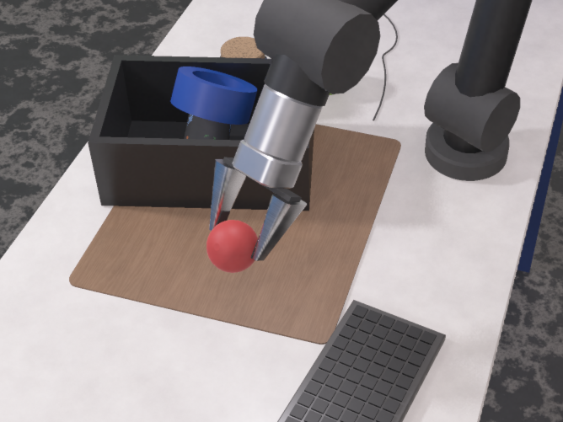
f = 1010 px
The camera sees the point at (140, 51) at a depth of 304.1 centimetres.
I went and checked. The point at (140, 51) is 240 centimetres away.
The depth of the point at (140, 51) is 240 centimetres.
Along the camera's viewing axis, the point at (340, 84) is 87.8 centimetres out.
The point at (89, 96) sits 228.5 centimetres from the camera.
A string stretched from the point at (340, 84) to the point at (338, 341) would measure 27 centimetres.
